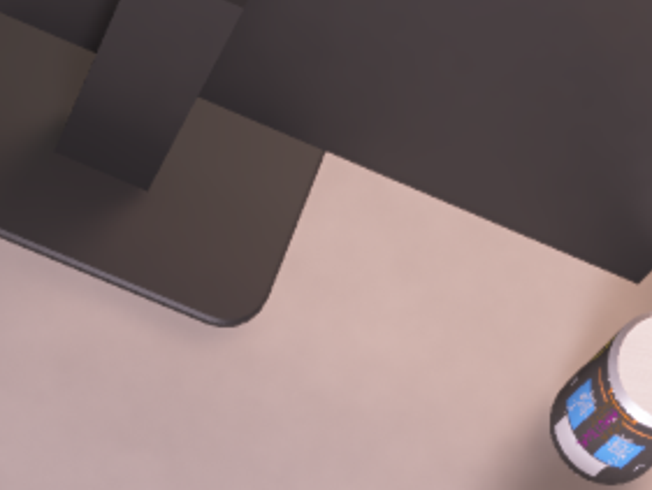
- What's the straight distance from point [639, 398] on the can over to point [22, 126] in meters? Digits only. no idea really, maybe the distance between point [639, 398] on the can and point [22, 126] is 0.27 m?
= 0.37
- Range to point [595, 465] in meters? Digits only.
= 1.91
